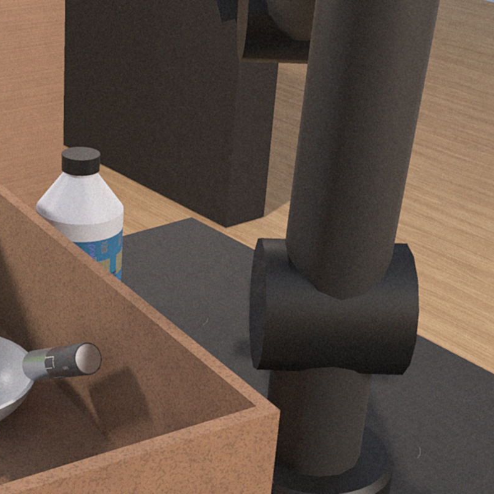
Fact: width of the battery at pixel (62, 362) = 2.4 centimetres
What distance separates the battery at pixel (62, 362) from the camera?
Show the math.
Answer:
True span ≈ 2.4 cm (from the question)
Edge pixels: (60, 346), (63, 377)
Span in the image = √((63 − 60)² + (377 − 346)²) = 31 px
Focal length ≈ 1090 px
Distance from the camera = focal length × true span ÷ span in the image = 1090 × 2.4 ÷ 31 = 84.4 cm
